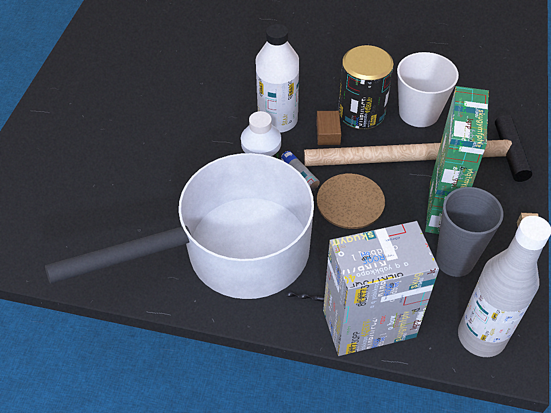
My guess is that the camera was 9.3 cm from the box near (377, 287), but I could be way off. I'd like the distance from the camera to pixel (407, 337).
~86.1 cm
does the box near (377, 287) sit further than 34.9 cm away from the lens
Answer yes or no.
Yes
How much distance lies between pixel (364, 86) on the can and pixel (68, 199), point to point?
~45.7 cm
